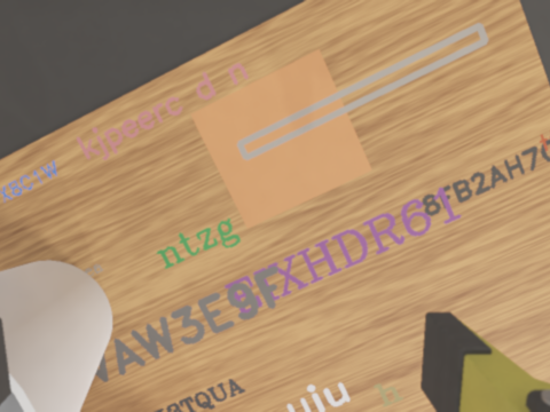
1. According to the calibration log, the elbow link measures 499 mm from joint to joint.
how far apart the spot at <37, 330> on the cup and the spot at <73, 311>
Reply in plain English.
The 3D distance between the spot at <37, 330> on the cup and the spot at <73, 311> comes to 29 mm.
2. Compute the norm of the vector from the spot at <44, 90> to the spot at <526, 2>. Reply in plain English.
The direct distance between the spot at <44, 90> and the spot at <526, 2> works out to 225 mm.
